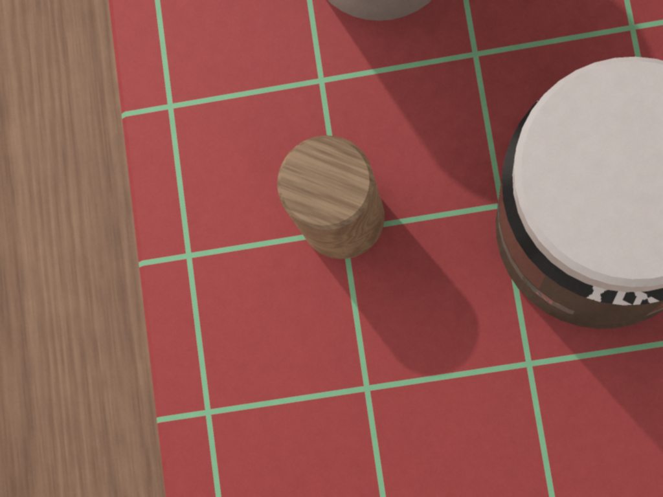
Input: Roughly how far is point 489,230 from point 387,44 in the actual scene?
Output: About 8 centimetres.
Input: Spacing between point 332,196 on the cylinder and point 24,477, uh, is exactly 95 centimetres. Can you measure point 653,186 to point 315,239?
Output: About 12 centimetres.
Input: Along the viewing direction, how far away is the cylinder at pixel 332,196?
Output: About 40 centimetres.
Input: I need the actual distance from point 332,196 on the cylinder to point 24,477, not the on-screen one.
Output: 95 centimetres.
